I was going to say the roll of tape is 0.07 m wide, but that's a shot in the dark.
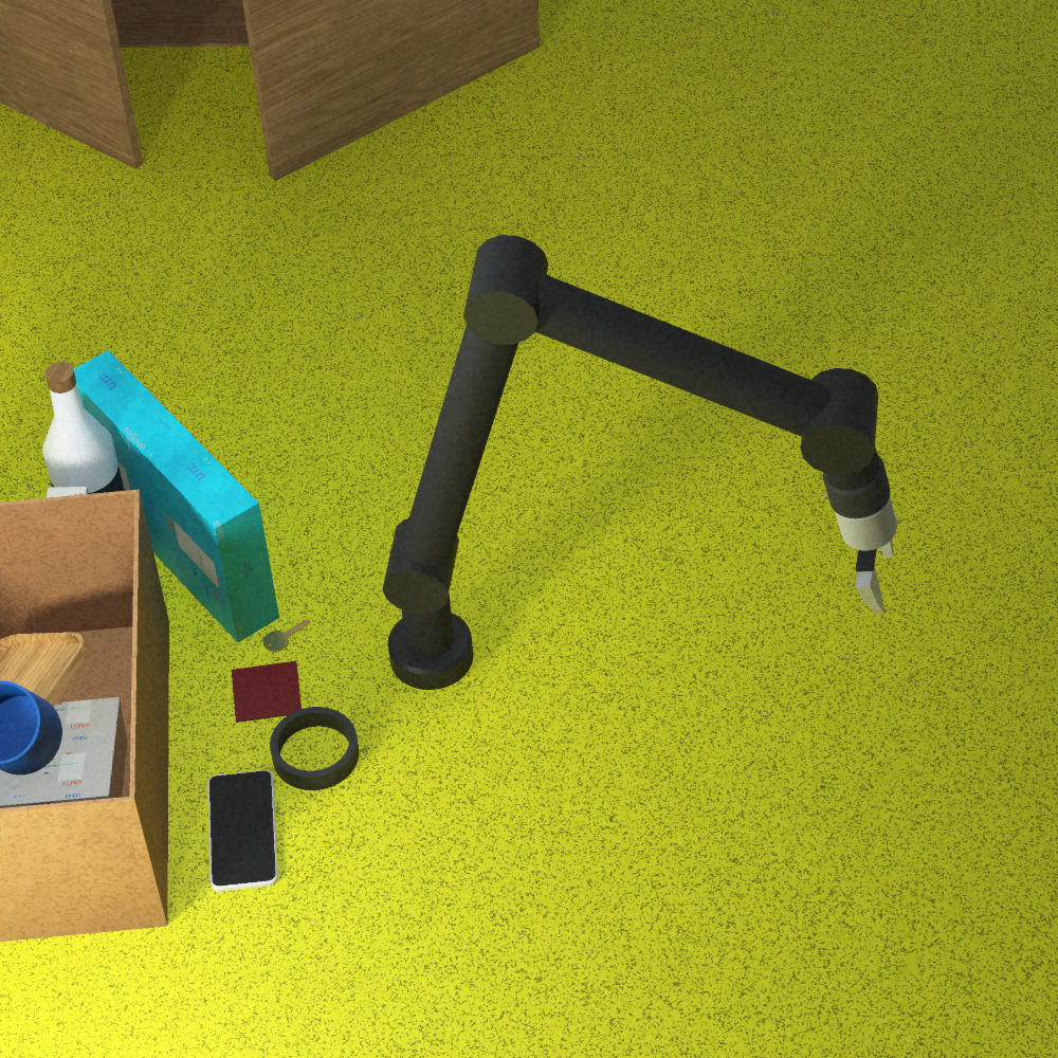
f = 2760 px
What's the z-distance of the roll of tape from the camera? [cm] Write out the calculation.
Physical size ~ 9.3 cm
Endpoints: (270, 748), (358, 748)
Apparent size = 358 - 270 = 88 px
Depth = focal length * physical size / apparent size = 2760 * 9.3 / 88 = 291.7 cm
